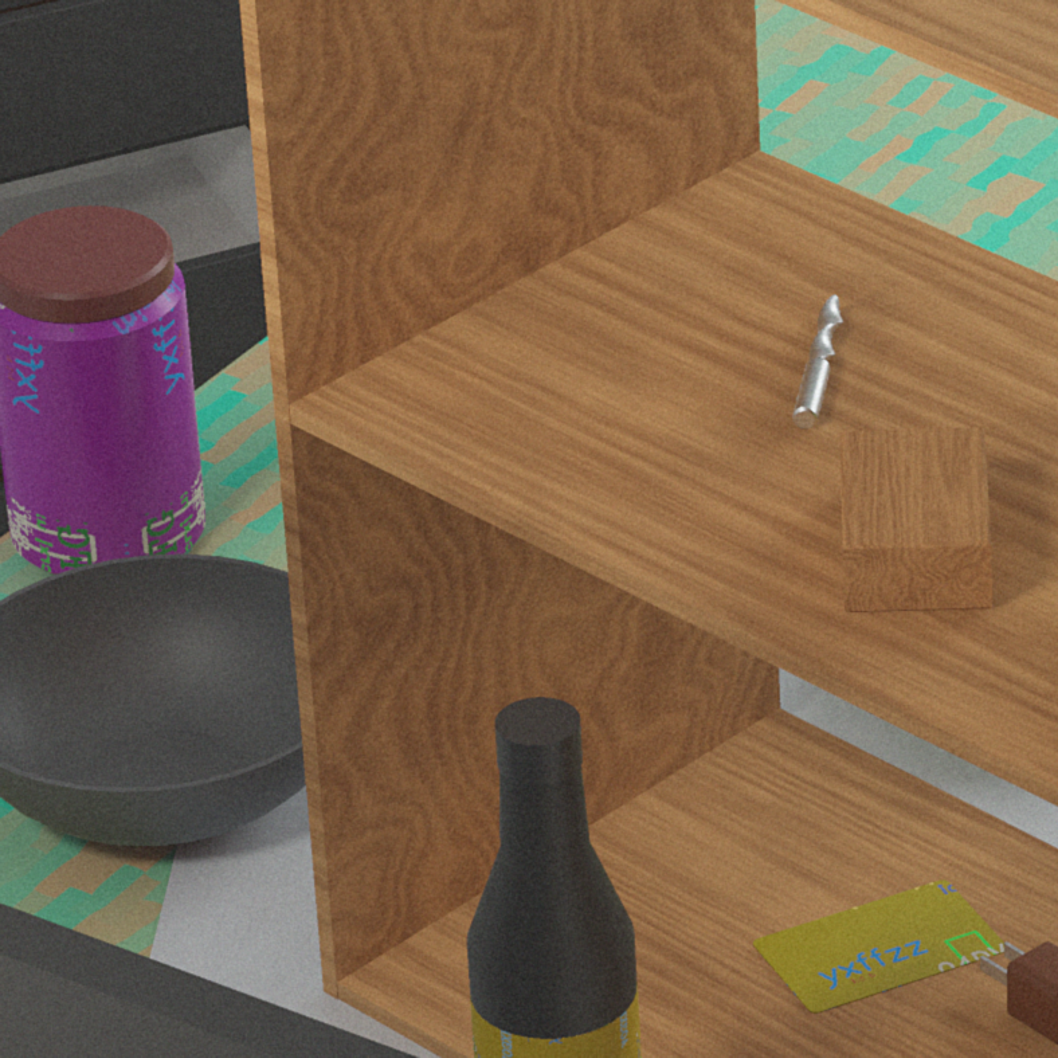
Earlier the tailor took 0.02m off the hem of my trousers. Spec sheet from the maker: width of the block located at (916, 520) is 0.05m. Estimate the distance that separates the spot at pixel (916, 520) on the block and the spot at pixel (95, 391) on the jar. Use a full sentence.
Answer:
Taking depth into account, the spot at pixel (916, 520) on the block and the spot at pixel (95, 391) on the jar are 0.58m apart.
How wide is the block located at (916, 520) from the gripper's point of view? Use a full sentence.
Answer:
Measured across, the block located at (916, 520) comes to 0.05m.
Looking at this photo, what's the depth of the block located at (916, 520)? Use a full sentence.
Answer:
The block located at (916, 520) has a depth from the camera of 2.21m.
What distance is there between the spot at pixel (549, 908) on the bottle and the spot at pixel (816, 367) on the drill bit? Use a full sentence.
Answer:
Between the spot at pixel (549, 908) on the bottle and the spot at pixel (816, 367) on the drill bit, the distance is 0.23m.
